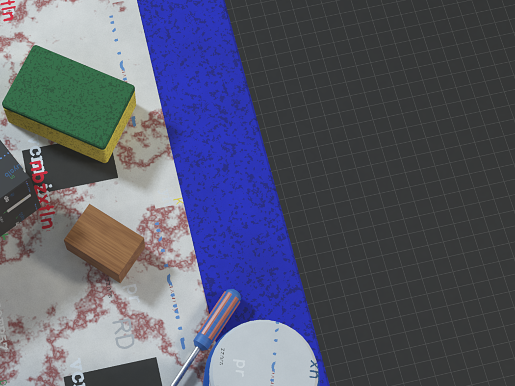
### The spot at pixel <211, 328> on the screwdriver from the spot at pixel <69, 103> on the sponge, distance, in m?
0.214 m

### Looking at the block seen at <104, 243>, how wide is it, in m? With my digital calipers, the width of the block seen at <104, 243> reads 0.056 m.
0.056 m

